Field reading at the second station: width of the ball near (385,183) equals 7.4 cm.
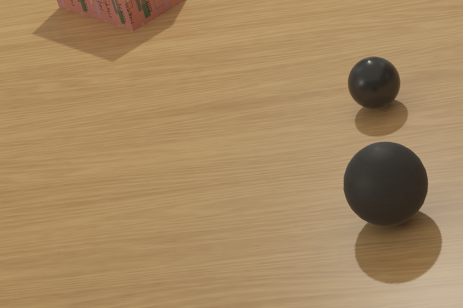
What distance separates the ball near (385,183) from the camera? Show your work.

Actual size: about 7.4 cm (from the question)
Endpoints: (343, 184), (427, 184)
Size in pixels = 427 - 343 = 84 px
Focal length: about 1650 px
Depth = focal length * actual size / size in pixels = 1650 * 7.4 / 84 = 145.4 cm
